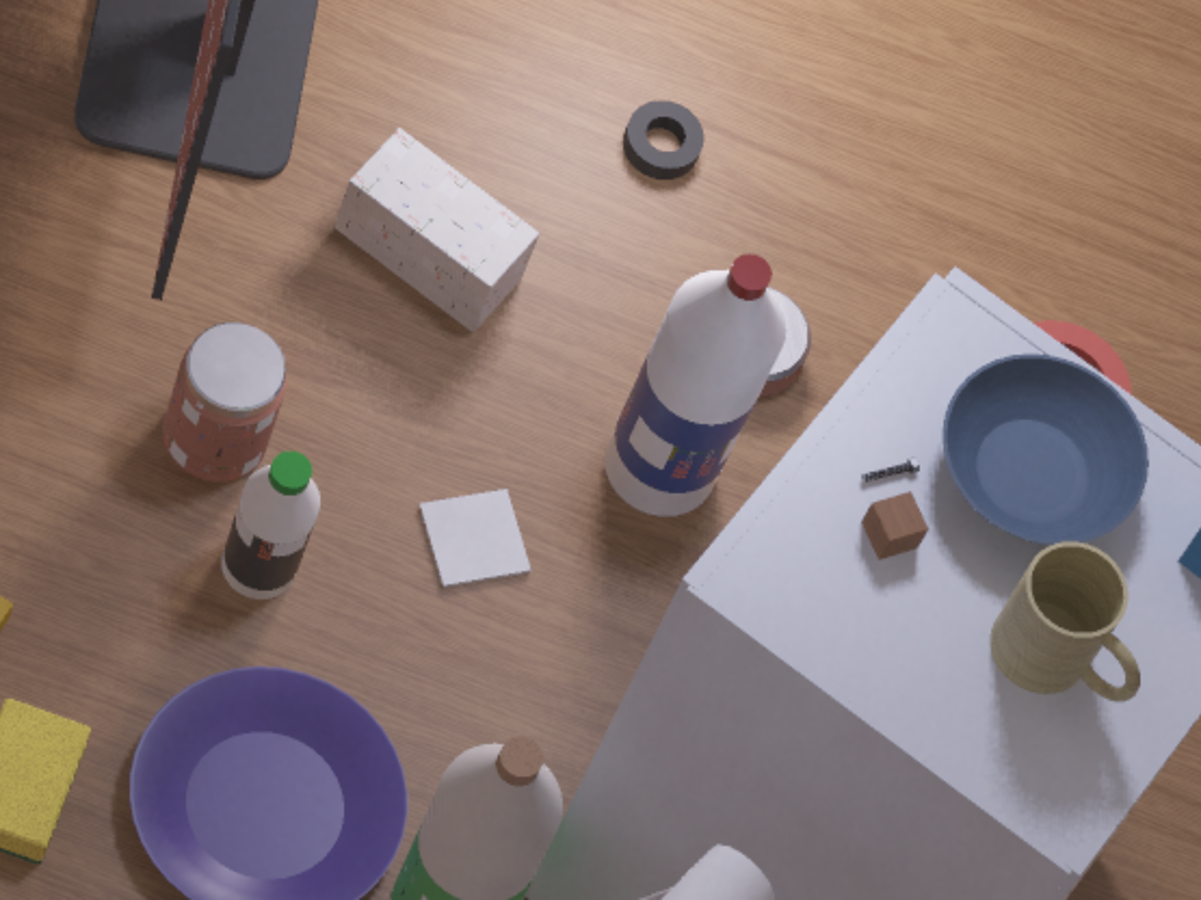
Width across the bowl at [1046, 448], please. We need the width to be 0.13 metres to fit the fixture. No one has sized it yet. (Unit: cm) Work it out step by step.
Distance ≈ 356.5 cm
Opposite edges: (970, 375), (1117, 522)
Apparent span = √((1117 - 970)² + (522 - 375)²) = 208 px
Focal length ≈ 5410 px
Real span = distance · apparent span / focal length = 356.5 · 208 / 5410 = 13.7 cm
